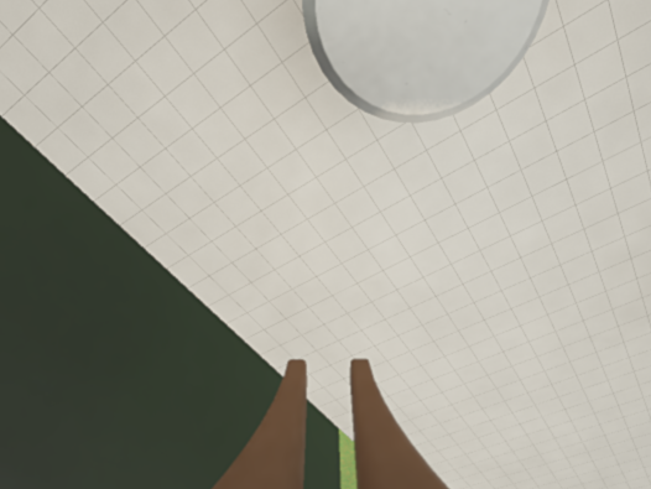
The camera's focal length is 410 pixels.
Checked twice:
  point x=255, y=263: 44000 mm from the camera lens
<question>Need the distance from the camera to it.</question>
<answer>44000 mm can't be right. It looks like about 308 mm.</answer>
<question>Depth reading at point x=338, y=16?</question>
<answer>123 mm</answer>
